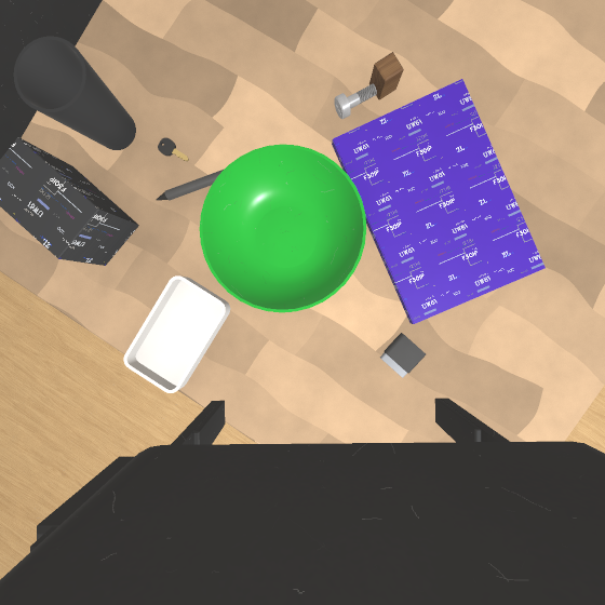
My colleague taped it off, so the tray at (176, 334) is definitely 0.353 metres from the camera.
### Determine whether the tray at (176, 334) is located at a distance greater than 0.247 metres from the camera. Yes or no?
yes

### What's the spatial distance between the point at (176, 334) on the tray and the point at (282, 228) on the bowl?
0.174 metres

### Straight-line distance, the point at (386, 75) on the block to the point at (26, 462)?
1.616 metres

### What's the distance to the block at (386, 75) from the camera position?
0.308 metres

